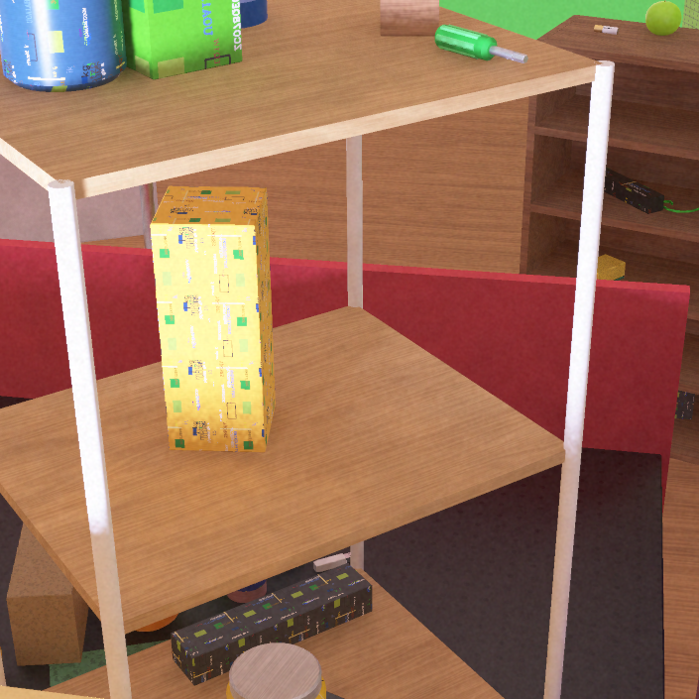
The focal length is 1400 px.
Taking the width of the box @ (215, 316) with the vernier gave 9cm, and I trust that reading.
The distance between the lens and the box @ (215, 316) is 110cm.
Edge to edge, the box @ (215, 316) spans 9cm.
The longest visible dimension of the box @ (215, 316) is 22cm.
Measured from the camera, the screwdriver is 100cm away.
